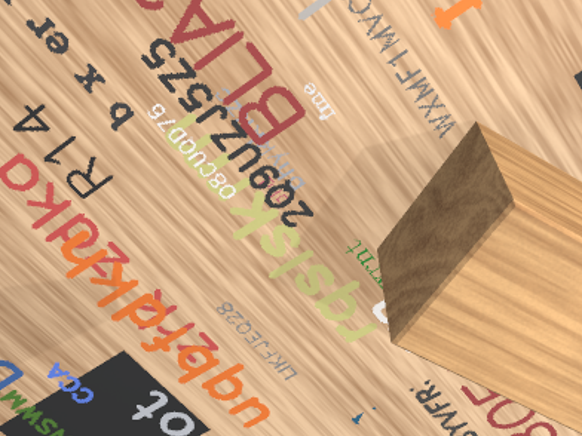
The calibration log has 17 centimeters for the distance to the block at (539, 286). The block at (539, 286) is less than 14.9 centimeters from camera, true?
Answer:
nope
